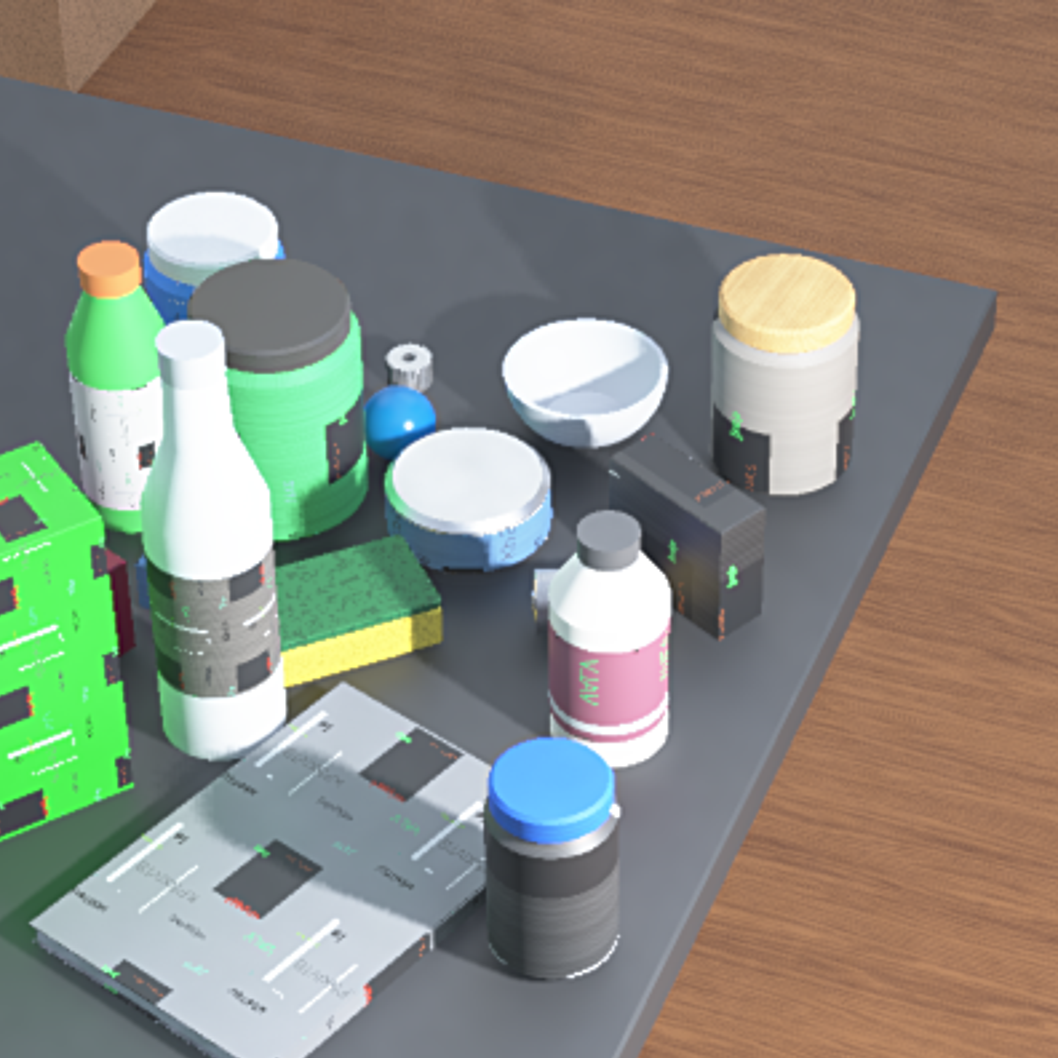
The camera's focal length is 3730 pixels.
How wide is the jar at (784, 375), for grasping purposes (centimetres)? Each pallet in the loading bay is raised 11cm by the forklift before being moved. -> about 7cm
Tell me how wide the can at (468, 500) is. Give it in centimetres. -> about 8cm
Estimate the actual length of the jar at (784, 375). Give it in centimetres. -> about 12cm
